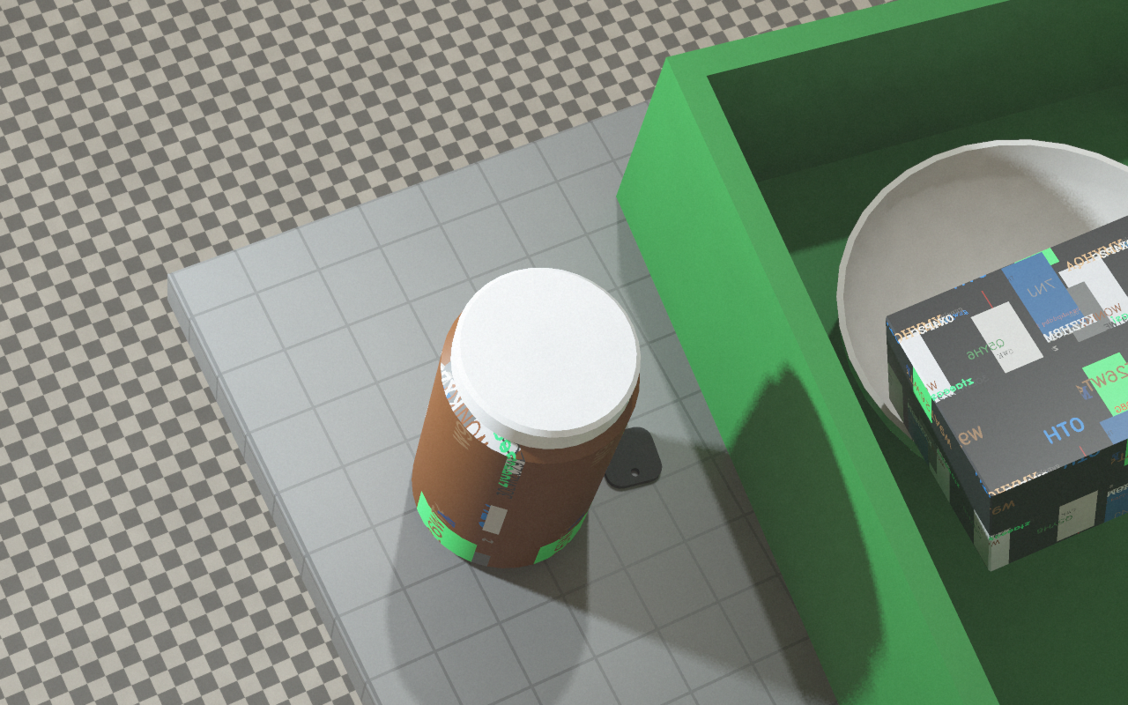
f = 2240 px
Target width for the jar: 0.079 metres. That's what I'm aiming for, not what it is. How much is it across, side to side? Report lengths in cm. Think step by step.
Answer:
Depth ≈ 88.0 cm
Edge pixels: (432, 391), (617, 444)
Size in the image = √((617 − 432)² + (444 − 391)²) = 192 px
True size = depth × size in the image / focal length = 88.0 × 192 / 2240 = 7.5 cm
